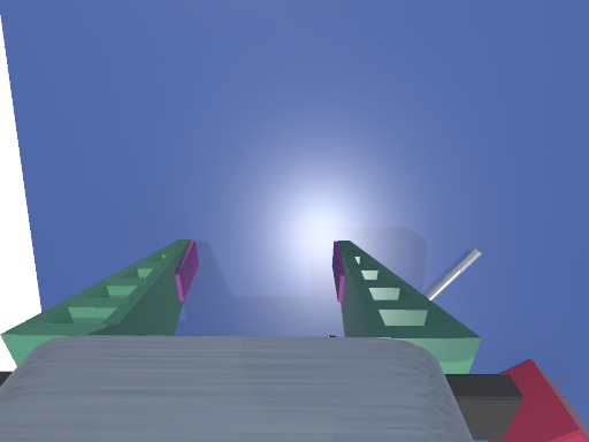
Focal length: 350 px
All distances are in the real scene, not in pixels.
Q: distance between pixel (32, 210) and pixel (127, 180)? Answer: About 40 millimetres
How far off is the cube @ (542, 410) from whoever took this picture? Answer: About 152 millimetres
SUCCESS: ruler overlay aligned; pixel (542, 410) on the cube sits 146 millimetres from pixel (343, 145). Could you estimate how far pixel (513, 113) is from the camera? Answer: About 112 millimetres
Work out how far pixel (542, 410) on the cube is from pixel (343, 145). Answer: 146 millimetres
